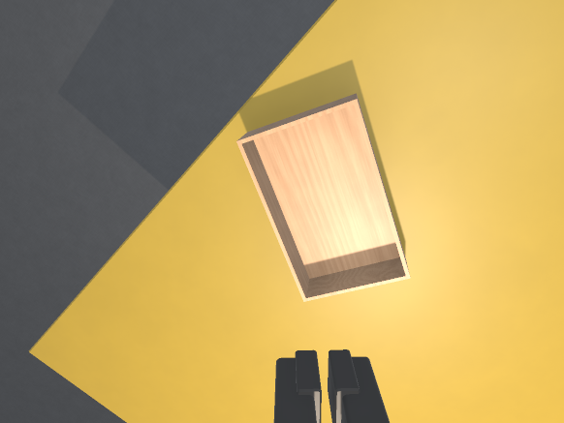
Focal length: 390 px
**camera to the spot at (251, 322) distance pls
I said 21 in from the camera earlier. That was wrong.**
18.8 in

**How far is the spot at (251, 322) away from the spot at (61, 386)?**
82.2 in

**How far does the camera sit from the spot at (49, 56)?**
53.6 in

